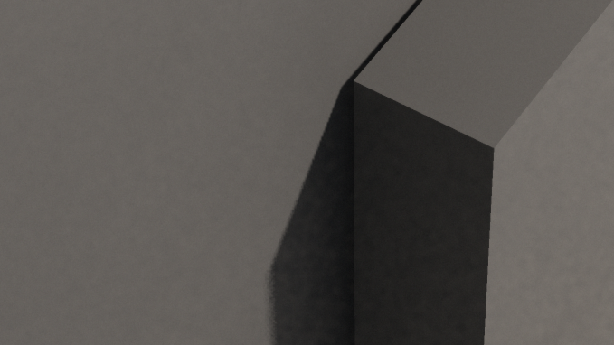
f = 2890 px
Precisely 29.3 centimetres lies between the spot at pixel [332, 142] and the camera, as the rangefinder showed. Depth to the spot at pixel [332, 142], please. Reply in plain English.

29.3 centimetres from the camera.

